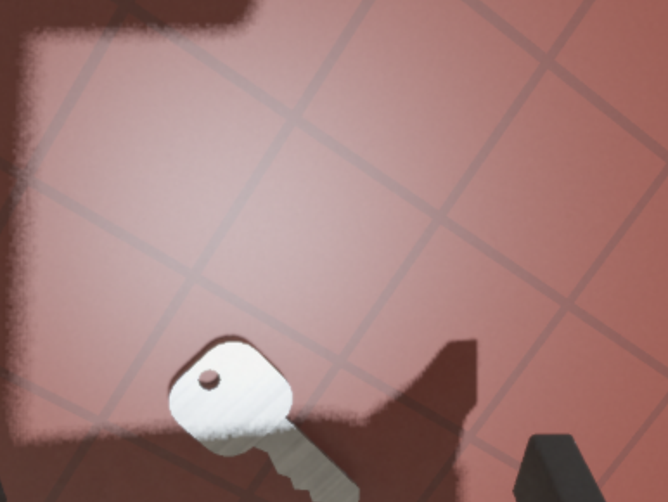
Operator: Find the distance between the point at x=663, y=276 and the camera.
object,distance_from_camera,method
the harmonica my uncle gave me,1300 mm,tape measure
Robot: about 132 mm
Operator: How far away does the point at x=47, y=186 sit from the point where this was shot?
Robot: about 102 mm
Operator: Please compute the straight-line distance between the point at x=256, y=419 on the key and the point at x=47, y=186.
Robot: about 52 mm
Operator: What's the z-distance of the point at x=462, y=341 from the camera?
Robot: about 125 mm
